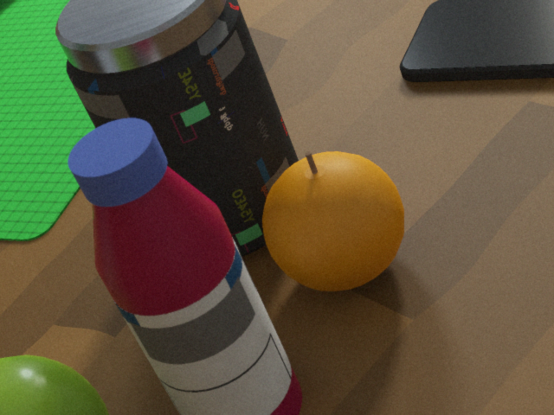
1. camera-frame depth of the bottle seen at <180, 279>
361 mm.
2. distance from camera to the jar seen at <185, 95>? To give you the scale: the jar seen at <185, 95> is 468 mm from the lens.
468 mm.
